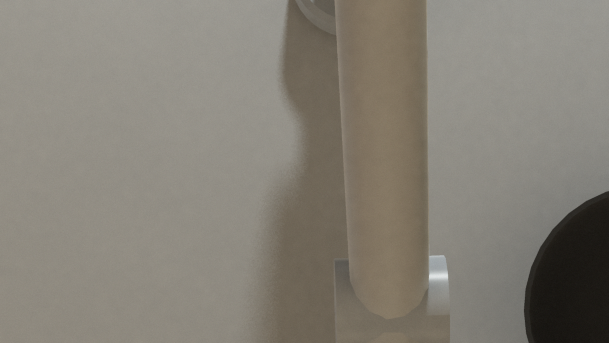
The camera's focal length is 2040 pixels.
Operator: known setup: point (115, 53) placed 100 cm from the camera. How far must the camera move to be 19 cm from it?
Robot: 81 cm
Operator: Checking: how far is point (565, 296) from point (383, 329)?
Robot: 12.9 cm
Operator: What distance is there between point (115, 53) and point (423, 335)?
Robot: 22.4 cm
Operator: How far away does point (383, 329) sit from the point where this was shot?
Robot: 88.6 cm
